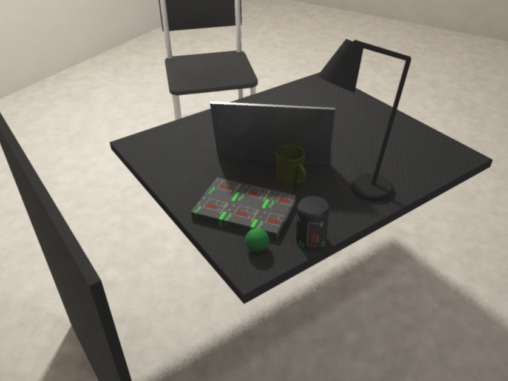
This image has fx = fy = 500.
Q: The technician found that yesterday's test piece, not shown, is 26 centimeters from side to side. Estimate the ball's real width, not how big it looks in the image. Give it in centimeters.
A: 5.4
